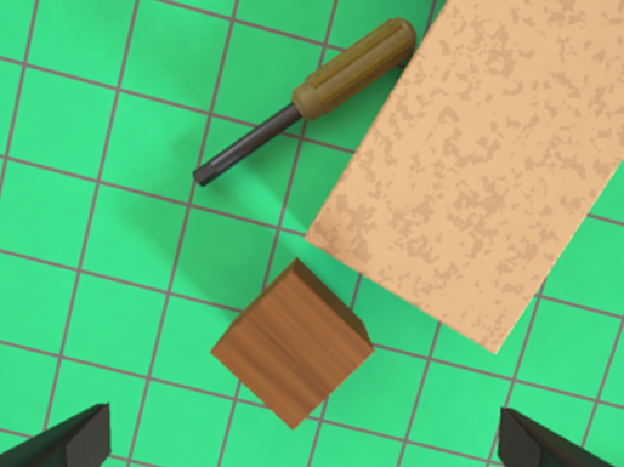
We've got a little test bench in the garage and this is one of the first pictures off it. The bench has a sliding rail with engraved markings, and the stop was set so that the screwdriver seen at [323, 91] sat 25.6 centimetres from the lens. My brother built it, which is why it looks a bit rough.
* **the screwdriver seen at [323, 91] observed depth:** 25.6 centimetres
